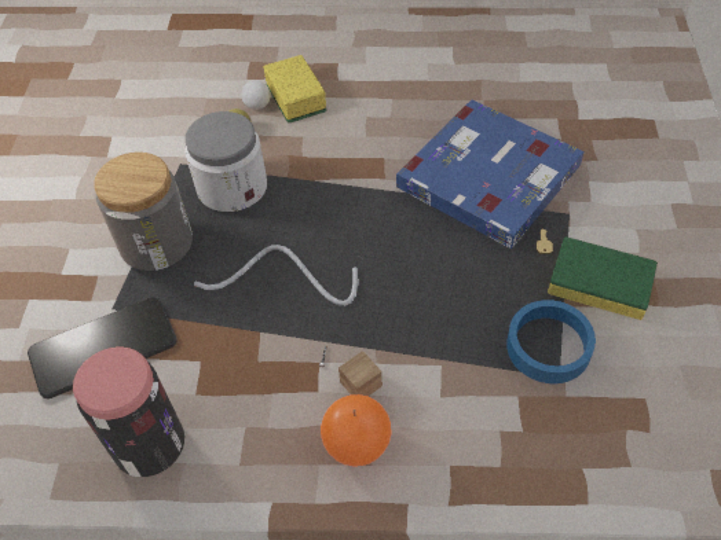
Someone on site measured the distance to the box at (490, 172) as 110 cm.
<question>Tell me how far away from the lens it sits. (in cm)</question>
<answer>110</answer>
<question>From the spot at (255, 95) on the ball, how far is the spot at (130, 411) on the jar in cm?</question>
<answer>58.9</answer>
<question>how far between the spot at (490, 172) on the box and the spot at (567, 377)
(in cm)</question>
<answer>32.1</answer>
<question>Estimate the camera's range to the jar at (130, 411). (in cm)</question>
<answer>77.3</answer>
